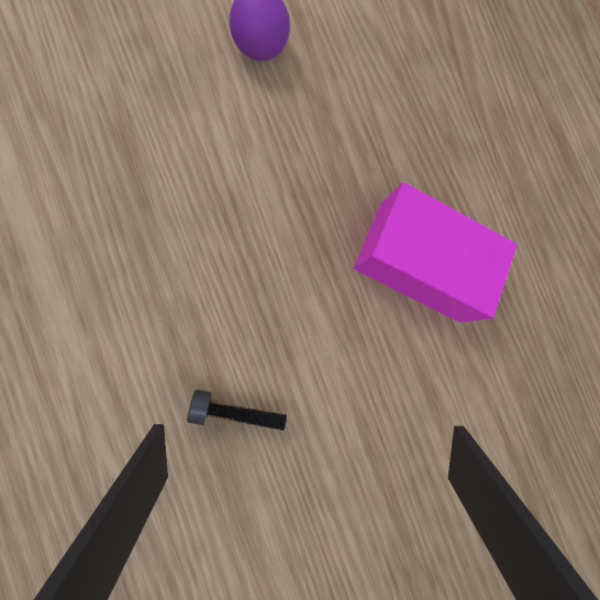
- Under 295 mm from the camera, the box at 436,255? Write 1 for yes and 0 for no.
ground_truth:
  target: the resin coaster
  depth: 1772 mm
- 1
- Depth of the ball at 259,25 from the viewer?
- about 228 mm
